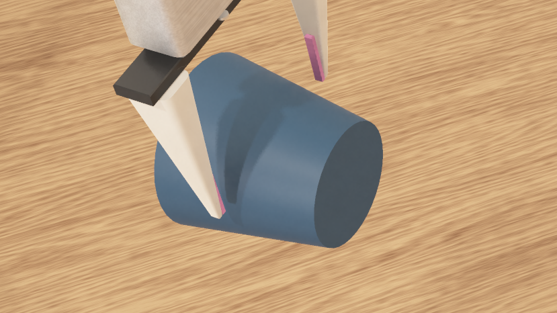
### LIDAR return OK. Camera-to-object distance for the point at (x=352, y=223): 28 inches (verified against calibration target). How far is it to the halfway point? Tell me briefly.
That would be 14 inches.

